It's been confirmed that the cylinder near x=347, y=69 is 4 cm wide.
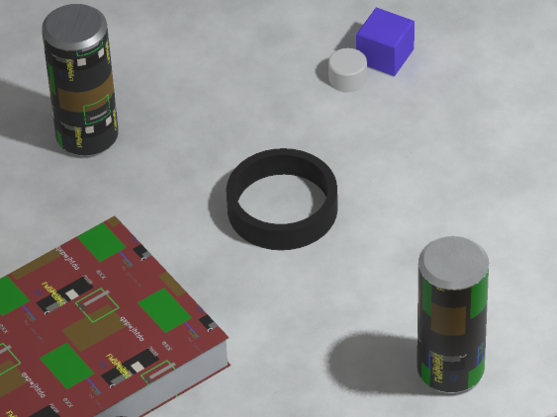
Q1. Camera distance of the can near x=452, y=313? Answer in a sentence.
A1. The distance from the camera to the can near x=452, y=313 is 270 cm.

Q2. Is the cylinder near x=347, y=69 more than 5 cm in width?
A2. Nope.

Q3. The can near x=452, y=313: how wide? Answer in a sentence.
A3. The width across the can near x=452, y=313 works out to 6 cm.

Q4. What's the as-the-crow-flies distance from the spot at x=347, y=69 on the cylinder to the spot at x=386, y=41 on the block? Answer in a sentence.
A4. Measured in 3D, the distance from the spot at x=347, y=69 on the cylinder to the spot at x=386, y=41 on the block is 5 cm.

